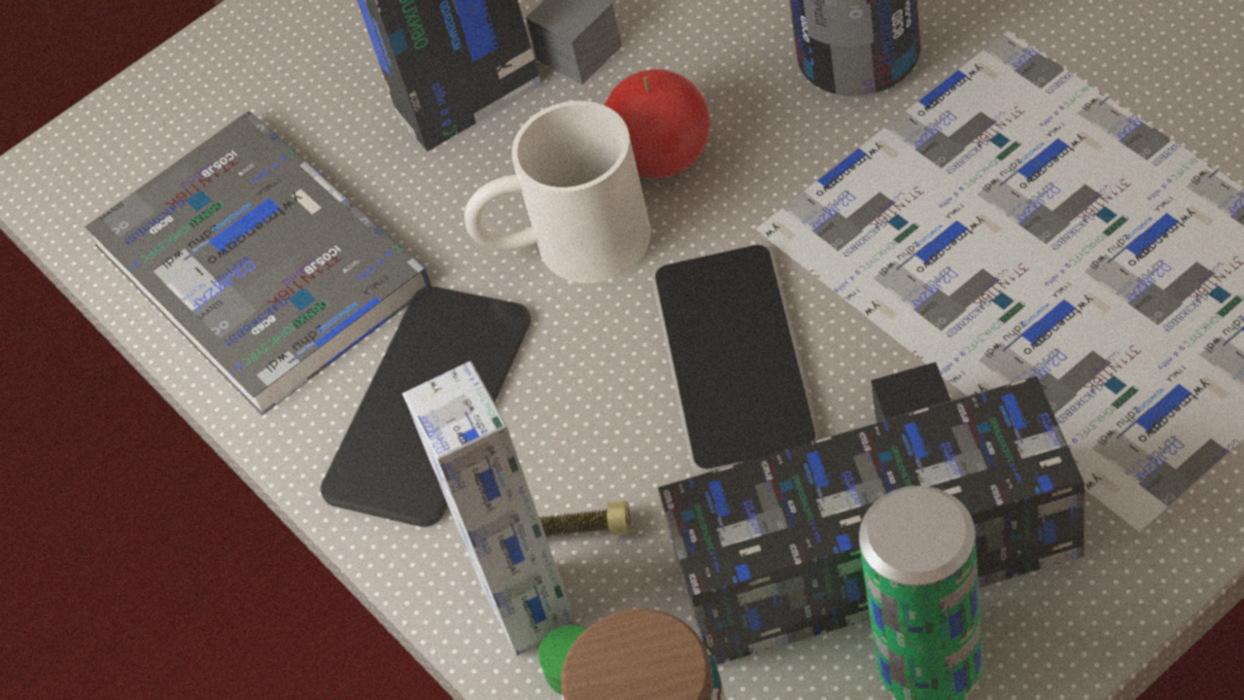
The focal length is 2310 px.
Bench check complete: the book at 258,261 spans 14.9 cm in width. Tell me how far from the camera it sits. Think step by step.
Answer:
True span = 14.9 cm (from the question)
Edges: (180, 332), (331, 184)
Span in pixels = √((331 − 180)² + (332 − 184)²) = 211 px
Depth = focal length × true span / span in pixels = 2310 × 14.9 / 211 = 163.1 cm
